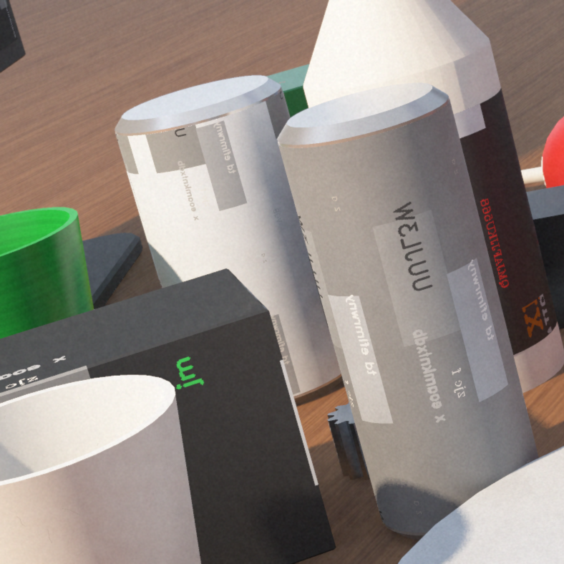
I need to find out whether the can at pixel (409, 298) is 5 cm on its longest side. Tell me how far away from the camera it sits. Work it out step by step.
Actual size ≈ 12.8 cm
Edge pixels: (356, 93), (467, 499)
Apparent size = √((467 - 356)² + (499 - 93)²) = 421 px
Focal length ≈ 1960 px
Distance = focal length · actual size / apparent size = 1960 · 12.8 / 421 = 59.6 cm
